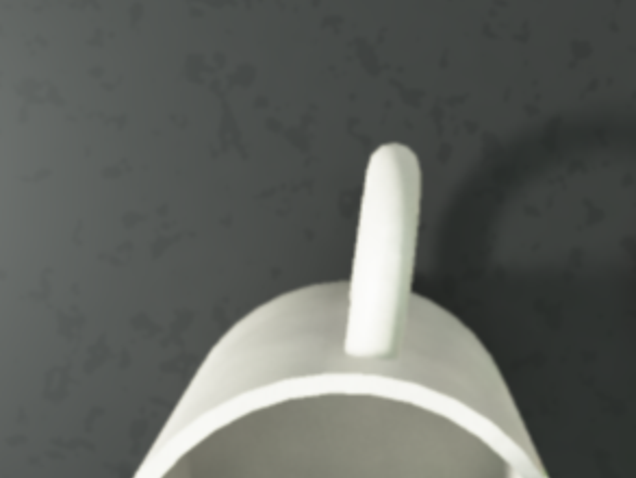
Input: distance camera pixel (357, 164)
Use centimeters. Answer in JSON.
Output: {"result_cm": 27.8}
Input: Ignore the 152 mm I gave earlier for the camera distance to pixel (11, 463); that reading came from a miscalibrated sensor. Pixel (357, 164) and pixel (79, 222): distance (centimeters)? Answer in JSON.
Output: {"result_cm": 6.8}
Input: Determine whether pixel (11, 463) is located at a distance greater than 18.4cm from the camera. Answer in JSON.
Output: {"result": true}
